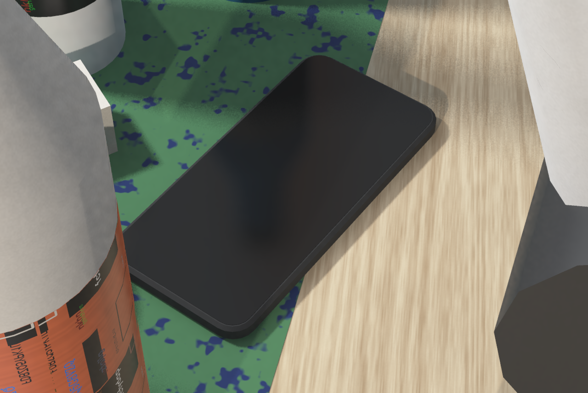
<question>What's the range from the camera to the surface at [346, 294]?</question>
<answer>Approx. 0.533 metres</answer>
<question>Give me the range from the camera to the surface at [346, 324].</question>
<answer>Approx. 0.523 metres</answer>
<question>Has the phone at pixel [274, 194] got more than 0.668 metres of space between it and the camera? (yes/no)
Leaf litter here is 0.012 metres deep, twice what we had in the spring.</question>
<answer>No</answer>
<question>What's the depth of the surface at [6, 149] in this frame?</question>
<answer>Approx. 0.308 metres</answer>
